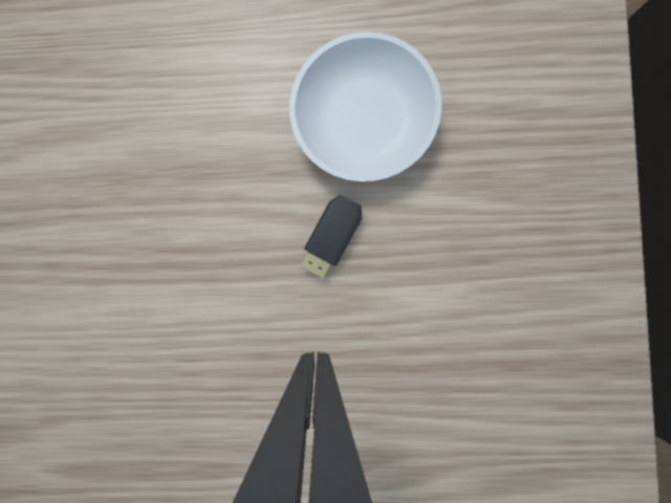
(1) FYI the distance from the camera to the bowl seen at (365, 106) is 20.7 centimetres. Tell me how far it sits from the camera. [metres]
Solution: 0.207 m
